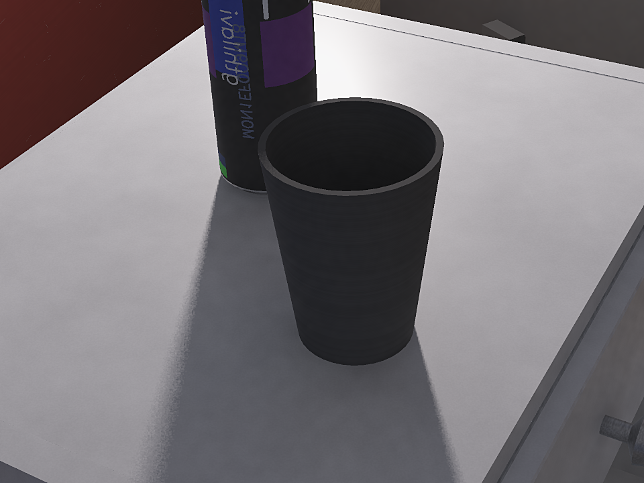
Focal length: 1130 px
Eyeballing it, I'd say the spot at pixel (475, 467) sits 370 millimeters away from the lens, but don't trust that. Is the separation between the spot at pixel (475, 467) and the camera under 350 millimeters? no
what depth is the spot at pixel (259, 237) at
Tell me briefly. The camera is 549 millimeters from the spot at pixel (259, 237).
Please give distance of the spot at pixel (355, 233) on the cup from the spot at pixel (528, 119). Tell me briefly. roughly 240 millimeters
